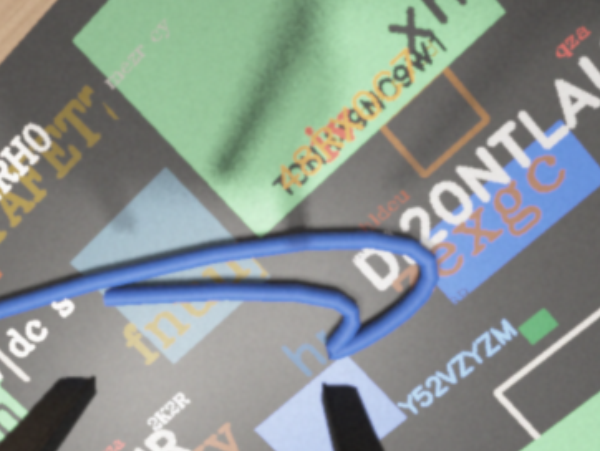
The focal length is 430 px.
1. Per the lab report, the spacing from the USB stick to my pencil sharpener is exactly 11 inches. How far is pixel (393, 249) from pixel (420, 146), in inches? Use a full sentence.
Between pixel (393, 249) and pixel (420, 146), the distance is 1.4 inches.
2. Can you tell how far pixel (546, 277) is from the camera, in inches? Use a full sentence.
The camera is separated from pixel (546, 277) by 6.2 inches.
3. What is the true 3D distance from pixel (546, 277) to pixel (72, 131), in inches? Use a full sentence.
The straight-line distance between pixel (546, 277) and pixel (72, 131) is 6.7 inches.
